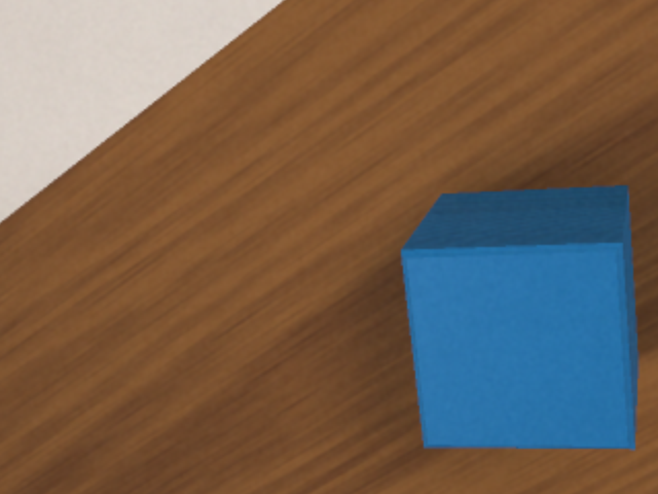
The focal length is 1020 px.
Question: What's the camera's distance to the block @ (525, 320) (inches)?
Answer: Approx. 7.4 inches

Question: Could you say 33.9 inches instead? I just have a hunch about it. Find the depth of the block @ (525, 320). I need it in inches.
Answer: Approx. 7.4 inches

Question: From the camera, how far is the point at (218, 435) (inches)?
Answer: Approx. 10.5 inches

